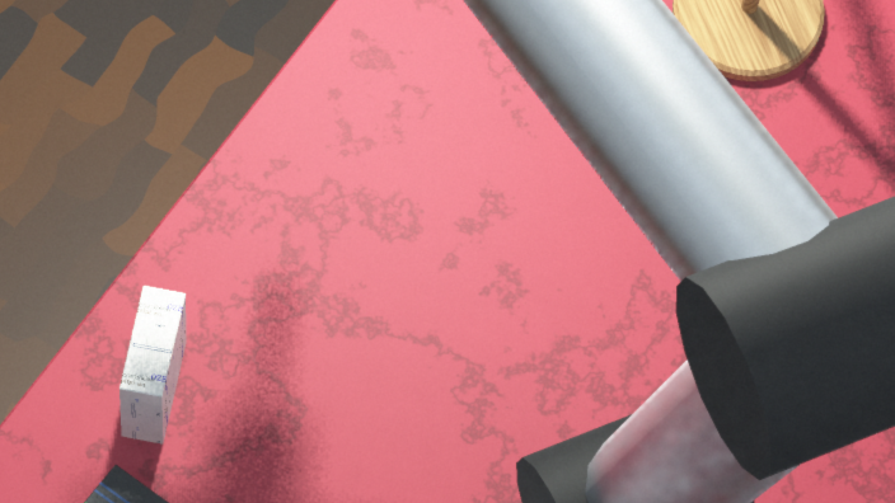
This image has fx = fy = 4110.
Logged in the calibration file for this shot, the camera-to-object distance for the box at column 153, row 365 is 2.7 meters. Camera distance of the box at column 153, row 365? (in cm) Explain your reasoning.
Depth = 270.0 cm (as stated)
No estimate is needed, so the answer is 270.0 cm.
